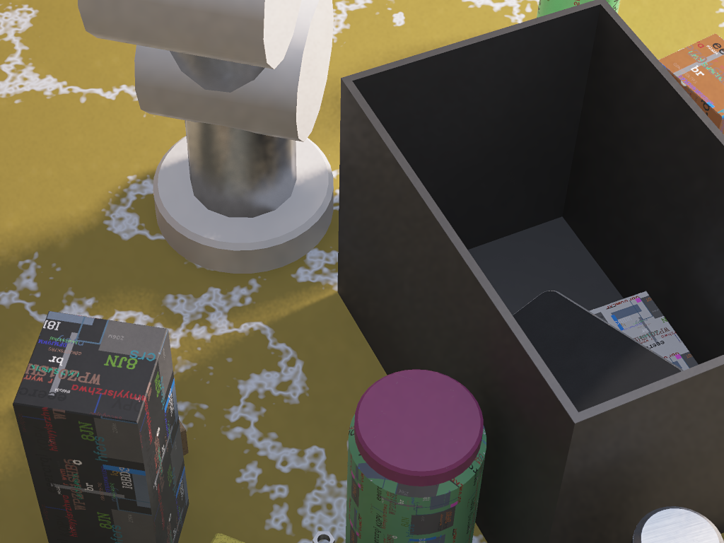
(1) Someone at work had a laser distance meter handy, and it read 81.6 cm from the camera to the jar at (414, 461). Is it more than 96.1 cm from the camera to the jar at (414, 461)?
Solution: no
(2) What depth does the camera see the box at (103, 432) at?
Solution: 79.4 cm
